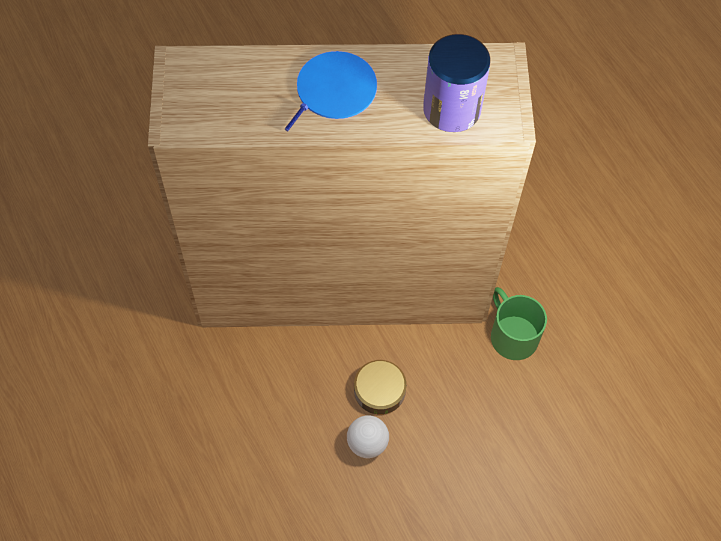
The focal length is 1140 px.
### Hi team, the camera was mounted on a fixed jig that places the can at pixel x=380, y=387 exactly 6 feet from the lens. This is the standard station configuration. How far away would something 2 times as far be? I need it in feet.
12

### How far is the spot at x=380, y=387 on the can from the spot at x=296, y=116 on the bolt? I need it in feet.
1.8

